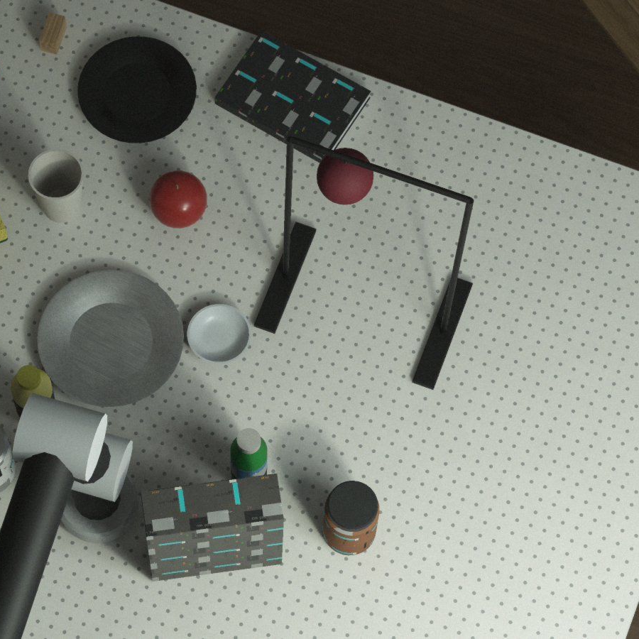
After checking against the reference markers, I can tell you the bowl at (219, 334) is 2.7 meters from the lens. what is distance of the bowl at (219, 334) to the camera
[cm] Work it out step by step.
Depth = 270.0 cm (your figure)
No estimate is needed, so the answer is 270.0 cm.
